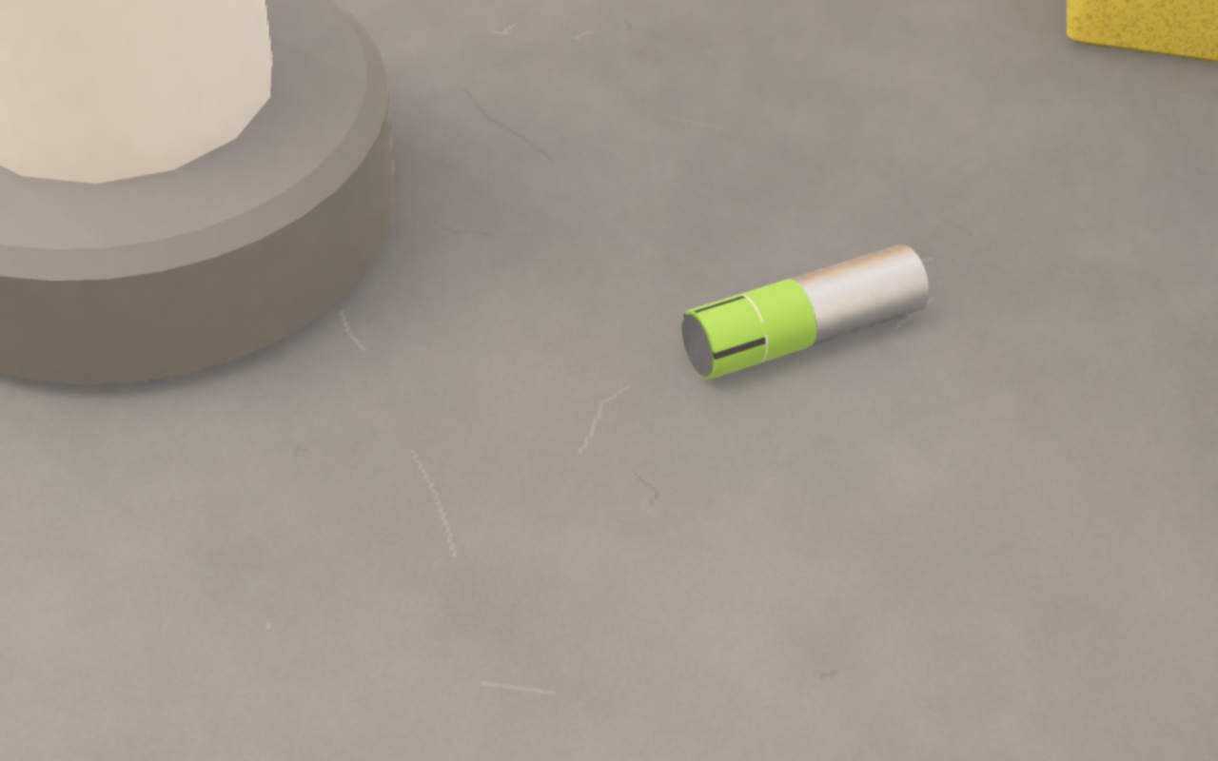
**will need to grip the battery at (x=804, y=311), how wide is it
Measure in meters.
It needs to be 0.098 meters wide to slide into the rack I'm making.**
0.014 meters.

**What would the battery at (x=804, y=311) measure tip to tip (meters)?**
0.052 meters.

